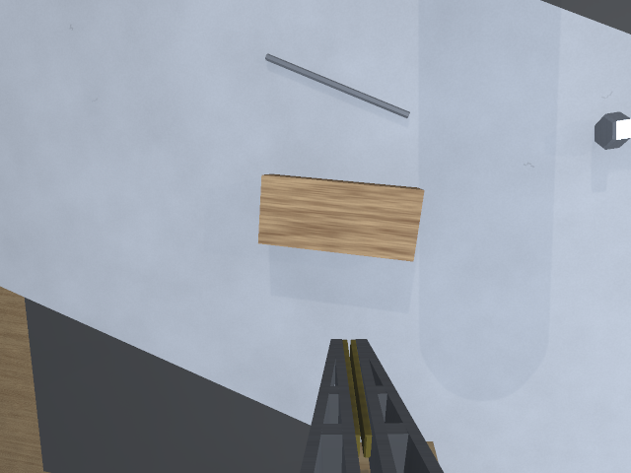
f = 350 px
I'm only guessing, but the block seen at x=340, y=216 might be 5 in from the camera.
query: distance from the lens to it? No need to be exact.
6 in.
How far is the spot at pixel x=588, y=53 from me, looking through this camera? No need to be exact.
Roughly 6 in from the viewpoint.
